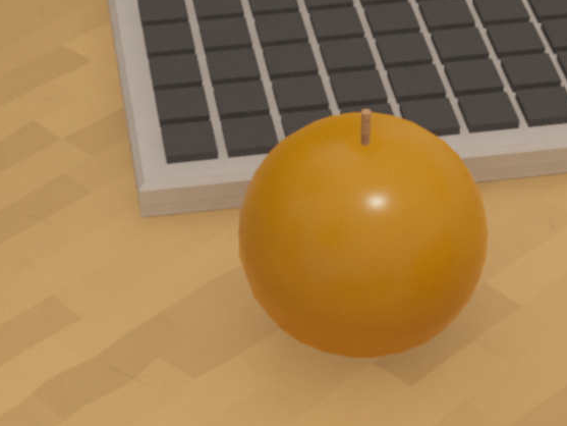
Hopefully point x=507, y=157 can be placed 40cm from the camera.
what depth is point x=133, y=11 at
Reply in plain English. The depth of point x=133, y=11 is 61cm.
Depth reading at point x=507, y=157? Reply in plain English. Seen from the camera, point x=507, y=157 lies at a depth of 55cm.
